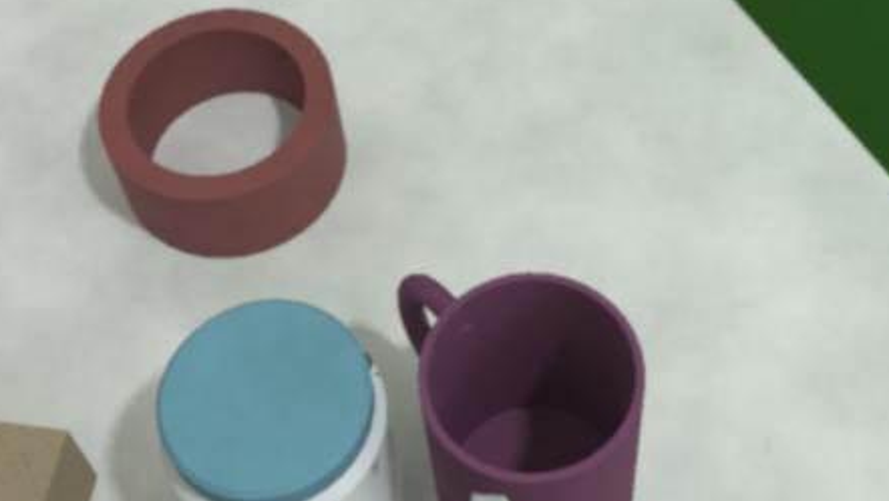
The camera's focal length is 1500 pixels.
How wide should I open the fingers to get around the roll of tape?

3.8 inches

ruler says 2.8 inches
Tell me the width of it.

2.8 inches

